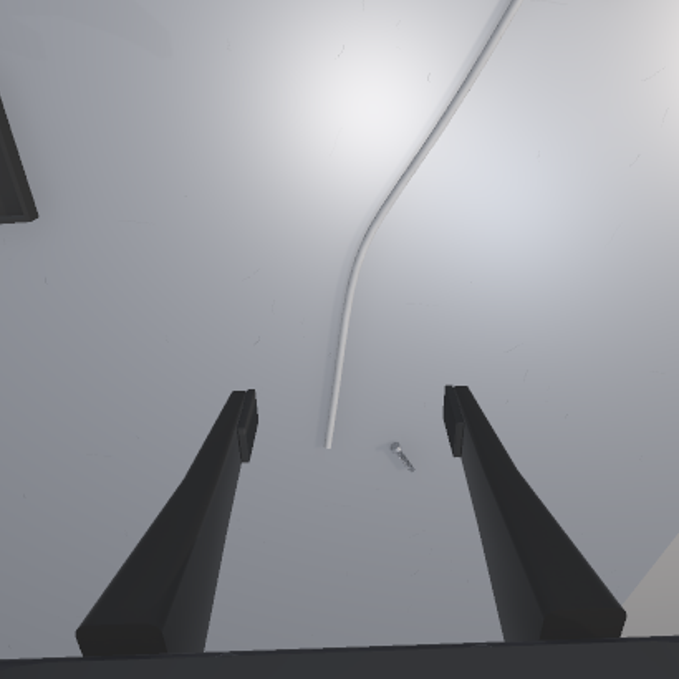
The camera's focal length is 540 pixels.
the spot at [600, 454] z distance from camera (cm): 47.2
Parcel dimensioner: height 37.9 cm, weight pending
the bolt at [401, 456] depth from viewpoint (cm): 46
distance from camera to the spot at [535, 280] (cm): 39.2
